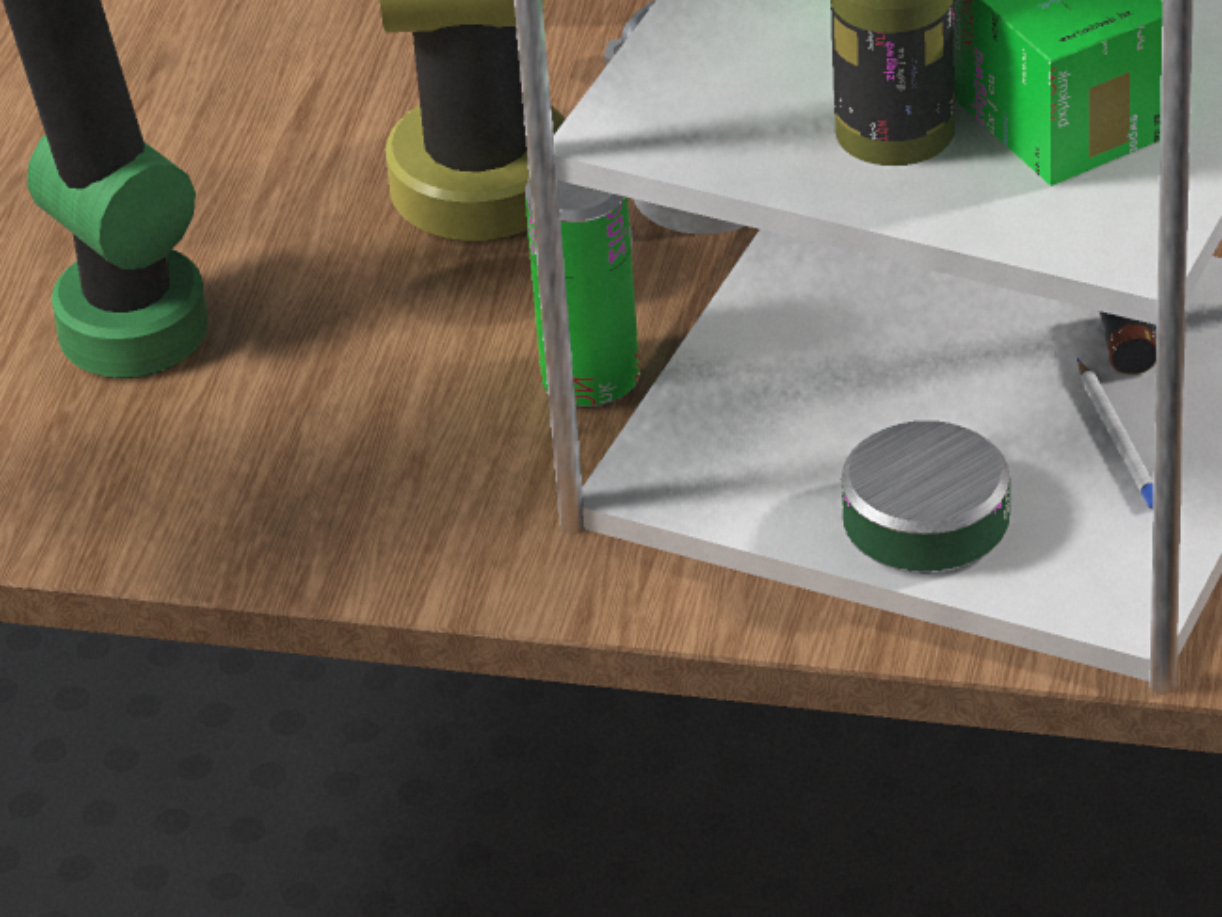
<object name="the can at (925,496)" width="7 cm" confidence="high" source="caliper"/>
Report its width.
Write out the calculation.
Real span = 7.0 cm (as stated)
No estimate is needed, so the answer is 7.0 cm.
